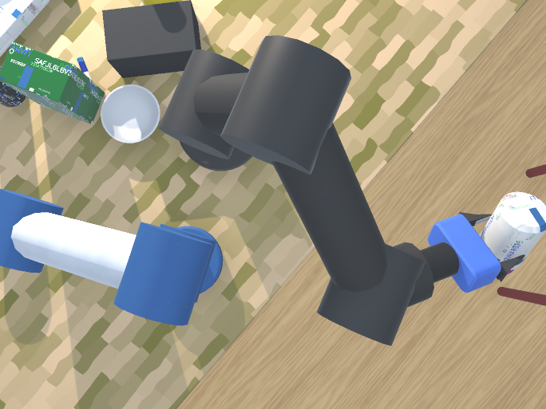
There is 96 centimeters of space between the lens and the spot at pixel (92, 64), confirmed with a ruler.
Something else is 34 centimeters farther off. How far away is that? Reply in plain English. Going by the figure you gave, it's 130 centimeters.
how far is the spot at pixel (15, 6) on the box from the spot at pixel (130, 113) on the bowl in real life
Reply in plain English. 24.1 centimeters
